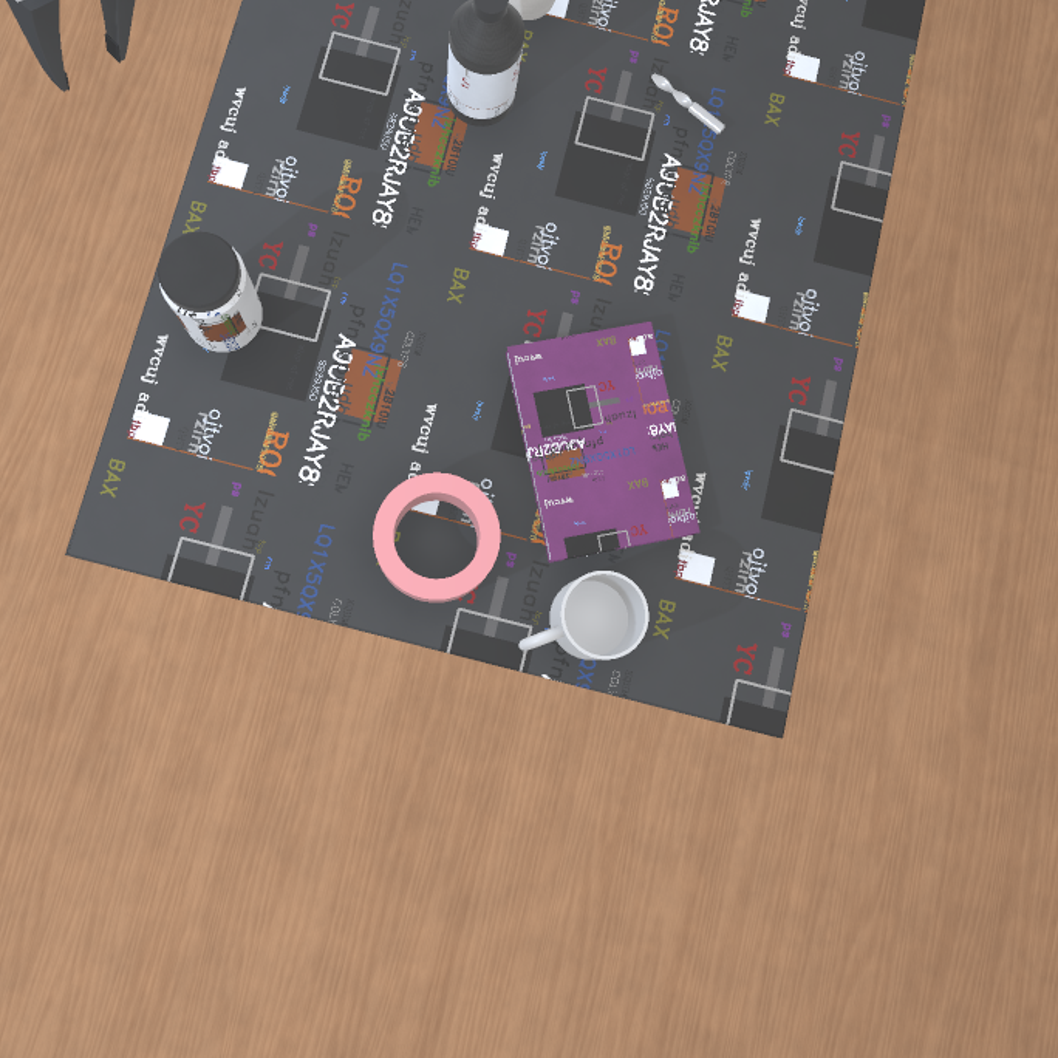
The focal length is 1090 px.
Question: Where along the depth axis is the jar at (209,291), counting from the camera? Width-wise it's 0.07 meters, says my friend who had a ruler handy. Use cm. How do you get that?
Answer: Real span = 7.0 cm (as stated)
Edge pixels: (174, 309), (246, 274)
Apparent span = sqrt((246 - 174)**2 + (309 - 274)**2) = 80 px
Depth = focal length * real span / apparent span = 1090 * 7.0 / 80 = 95.4 cm
